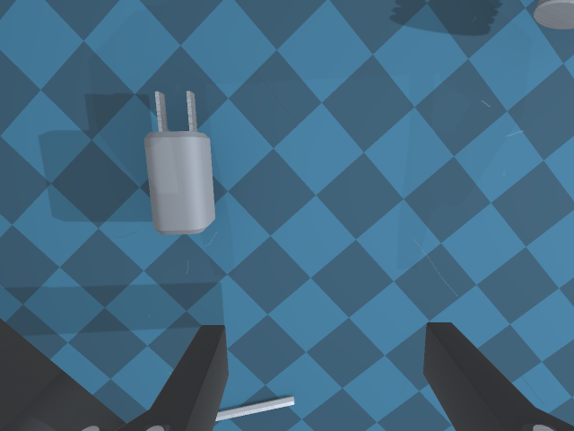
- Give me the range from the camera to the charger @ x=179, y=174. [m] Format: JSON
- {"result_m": 0.12}
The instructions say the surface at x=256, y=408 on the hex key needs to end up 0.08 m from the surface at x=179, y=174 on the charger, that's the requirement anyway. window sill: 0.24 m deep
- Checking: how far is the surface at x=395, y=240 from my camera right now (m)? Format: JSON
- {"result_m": 0.16}
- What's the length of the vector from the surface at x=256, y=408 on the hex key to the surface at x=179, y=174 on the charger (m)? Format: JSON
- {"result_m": 0.13}
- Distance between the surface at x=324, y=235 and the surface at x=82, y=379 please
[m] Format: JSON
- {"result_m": 0.15}
